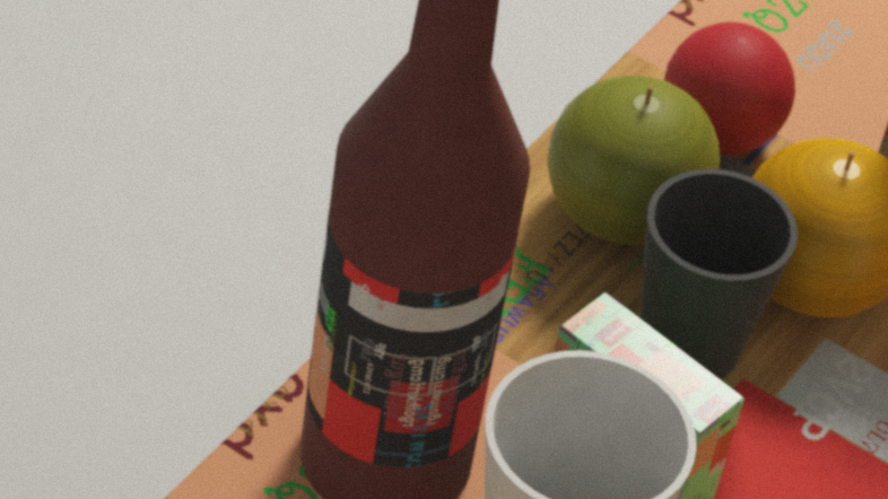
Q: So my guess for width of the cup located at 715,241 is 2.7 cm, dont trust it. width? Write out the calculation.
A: Distance from the camera: about 121.5 cm
Edges: (646, 233), (770, 296)
Apparent size = sqrt((770 - 646)^2 + (296 - 233)^2) = 139 px
Focal length: about 2790 px
Physical size = distance from the camera * apparent size / focal length = 121.5 * 139 / 2790 = 6.1 cm
